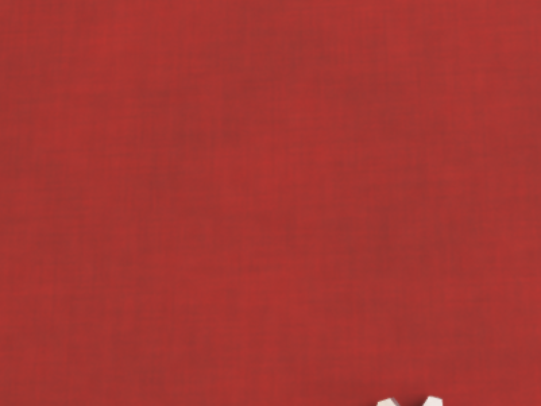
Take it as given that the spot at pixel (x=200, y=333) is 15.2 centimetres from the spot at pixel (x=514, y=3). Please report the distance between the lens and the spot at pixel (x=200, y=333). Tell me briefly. That's 25.5 centimetres.
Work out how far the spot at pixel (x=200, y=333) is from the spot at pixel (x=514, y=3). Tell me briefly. The answer is 15.2 centimetres.
